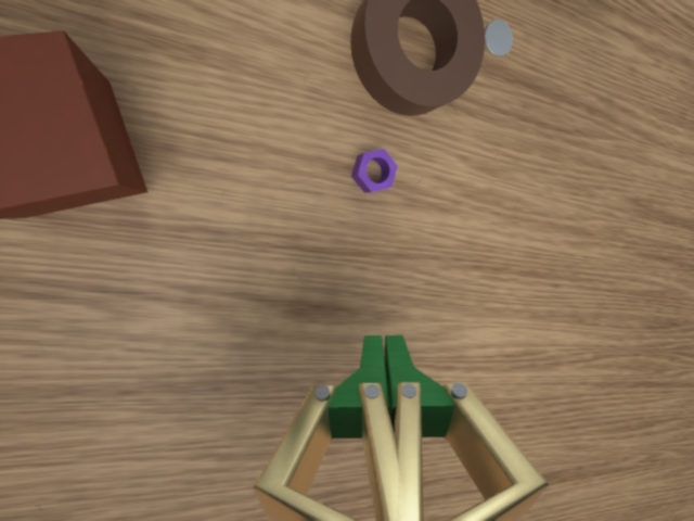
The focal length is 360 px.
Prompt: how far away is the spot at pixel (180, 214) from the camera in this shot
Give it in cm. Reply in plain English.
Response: The distance from the camera to the spot at pixel (180, 214) is 15.9 cm.

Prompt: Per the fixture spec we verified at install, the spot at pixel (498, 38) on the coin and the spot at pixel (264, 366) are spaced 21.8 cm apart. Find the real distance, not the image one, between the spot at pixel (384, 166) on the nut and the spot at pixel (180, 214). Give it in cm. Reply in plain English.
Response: The spot at pixel (384, 166) on the nut and the spot at pixel (180, 214) are 10 cm apart.

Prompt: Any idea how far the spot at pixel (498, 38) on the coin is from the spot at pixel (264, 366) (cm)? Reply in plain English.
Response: The distance from the spot at pixel (498, 38) on the coin to the spot at pixel (264, 366) is 21.8 cm.

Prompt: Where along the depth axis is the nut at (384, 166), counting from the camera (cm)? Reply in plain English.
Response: Along the camera's viewing axis, the nut at (384, 166) is 18.2 cm out.

